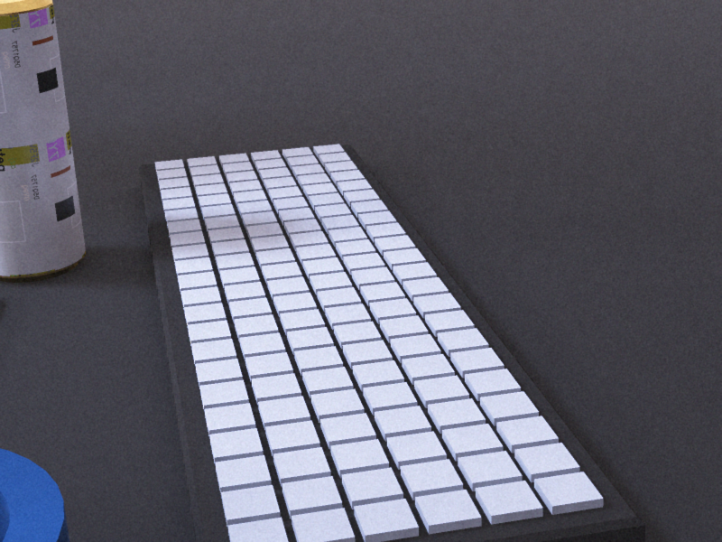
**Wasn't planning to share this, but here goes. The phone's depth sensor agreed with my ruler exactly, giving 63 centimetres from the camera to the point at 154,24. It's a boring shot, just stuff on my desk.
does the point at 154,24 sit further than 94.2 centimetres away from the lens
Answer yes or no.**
No

